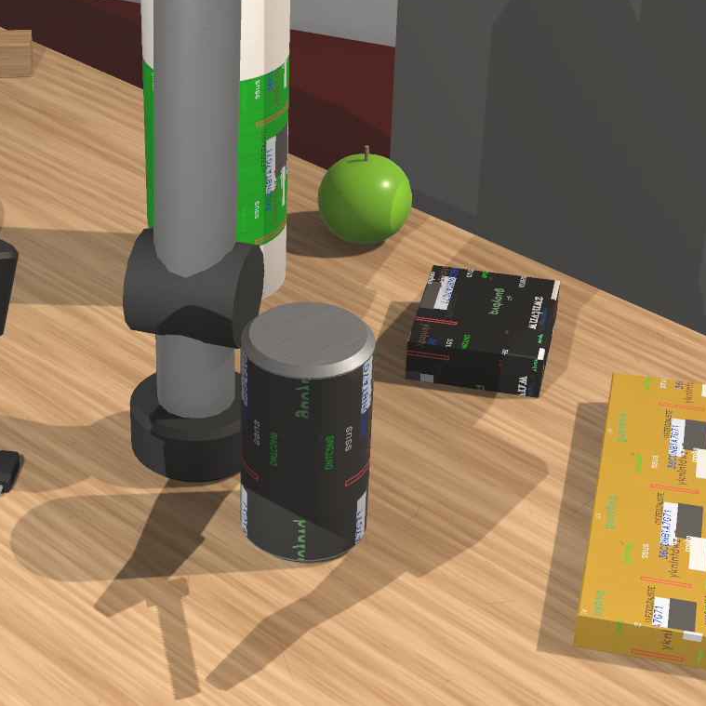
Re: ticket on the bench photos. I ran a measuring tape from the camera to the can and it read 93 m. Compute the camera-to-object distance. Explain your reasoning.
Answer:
93 m can't be right, so I'll go by the picture.
True span ≈ 6.4 cm
Edges: (241, 431), (370, 432)
Span in pixels = √((370 - 241)² + (432 - 431)²) = 129 px
Focal length ≈ 1860 px
Depth = focal length × true span / span in pixels = 1860 × 6.4 / 129 = 92.3 cm
